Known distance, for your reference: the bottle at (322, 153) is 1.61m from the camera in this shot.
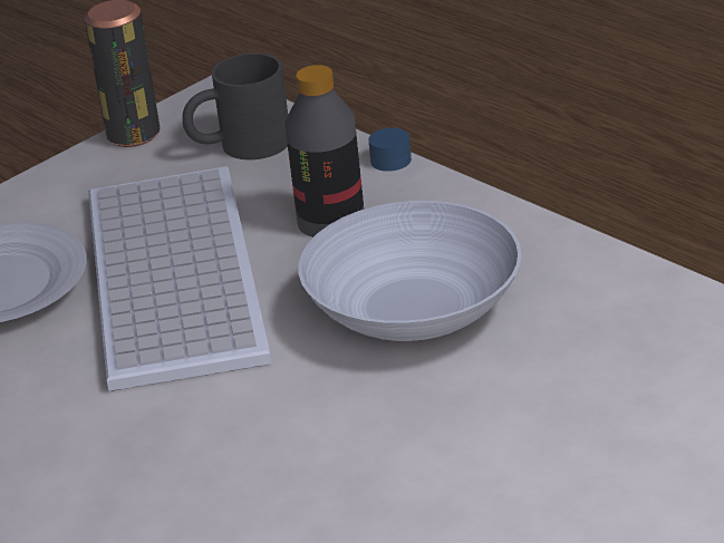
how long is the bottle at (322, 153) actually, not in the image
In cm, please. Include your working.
Distance from the camera = 161.0 cm (your figure)
Endpoints: (313, 66), (331, 222)
Apparent size = sqrt((331 - 313)^2 + (222 - 66)^2) = 157 px
Focal length ≈ 1910 px
Real size = distance from the camera * apparent size / focal length = 161.0 * 157 / 1910 = 13.2 cm
